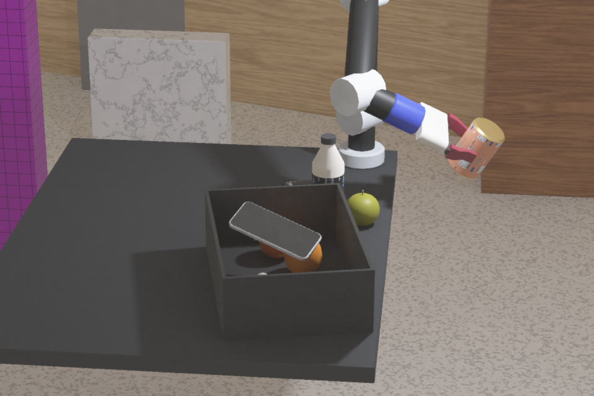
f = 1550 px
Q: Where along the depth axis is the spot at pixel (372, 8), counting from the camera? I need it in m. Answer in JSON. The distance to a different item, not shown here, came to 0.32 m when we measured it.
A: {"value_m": 3.19}
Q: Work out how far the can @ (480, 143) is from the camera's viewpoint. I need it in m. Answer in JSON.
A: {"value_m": 3.12}
